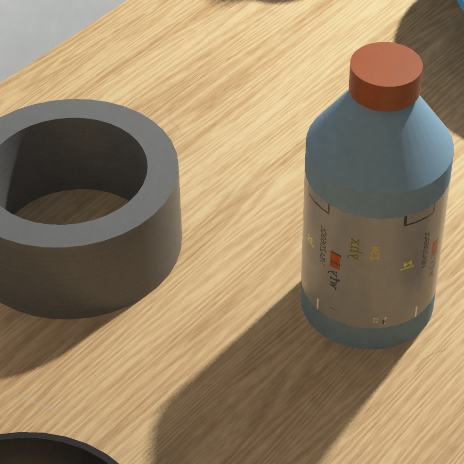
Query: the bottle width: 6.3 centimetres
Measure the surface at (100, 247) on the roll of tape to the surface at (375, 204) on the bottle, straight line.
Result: 13.2 centimetres
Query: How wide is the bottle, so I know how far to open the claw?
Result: 6.3 centimetres
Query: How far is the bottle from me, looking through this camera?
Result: 59.5 centimetres
